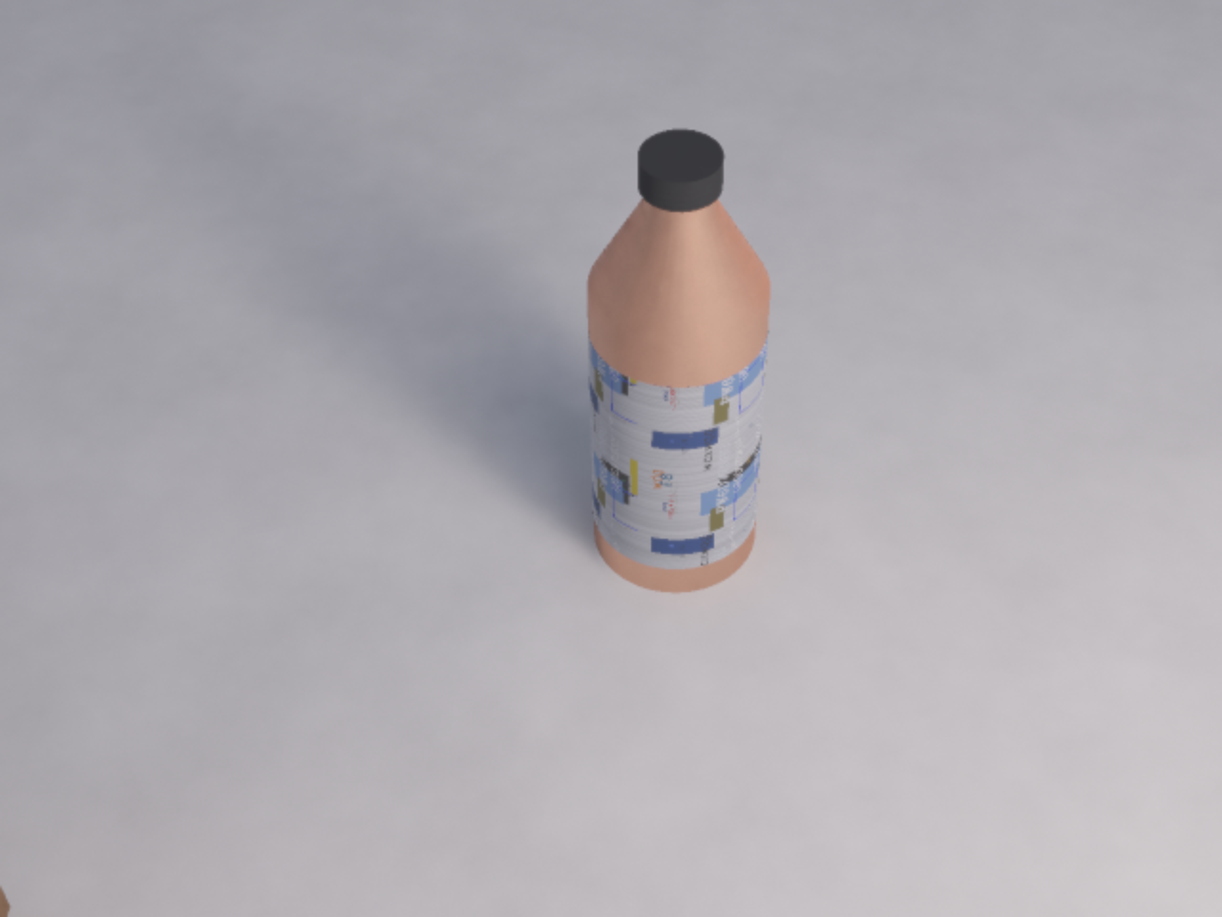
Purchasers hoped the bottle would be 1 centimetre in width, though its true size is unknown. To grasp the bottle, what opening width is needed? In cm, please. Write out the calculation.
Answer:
Distance ≈ 71.3 cm
Edge pixels: (589, 360), (764, 360)
Size in pixels = 764 − 589 = 175 px
Focal length ≈ 1920 px
Real size = distance × size in pixels / focal length = 71.3 × 175 / 1920 = 6.5 cm
